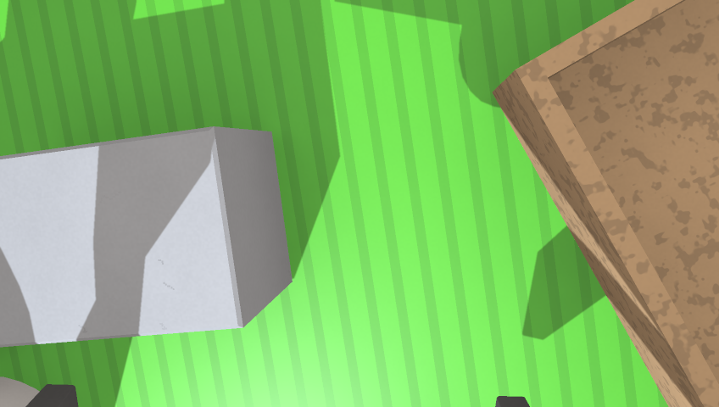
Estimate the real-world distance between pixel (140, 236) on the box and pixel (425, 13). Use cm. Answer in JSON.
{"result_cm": 9}
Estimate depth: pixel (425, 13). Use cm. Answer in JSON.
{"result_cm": 14.4}
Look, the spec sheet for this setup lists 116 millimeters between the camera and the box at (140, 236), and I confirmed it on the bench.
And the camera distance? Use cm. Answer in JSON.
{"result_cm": 11.6}
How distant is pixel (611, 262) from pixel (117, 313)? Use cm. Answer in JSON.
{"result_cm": 10.6}
